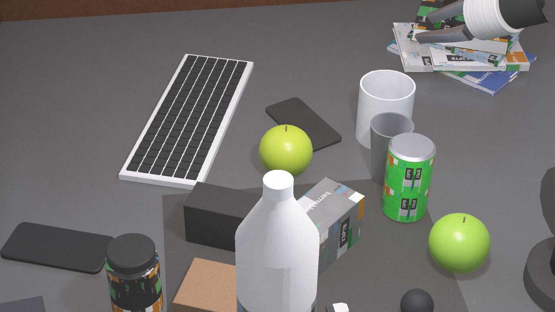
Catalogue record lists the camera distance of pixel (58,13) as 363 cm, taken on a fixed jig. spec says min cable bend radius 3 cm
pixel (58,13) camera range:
363 cm
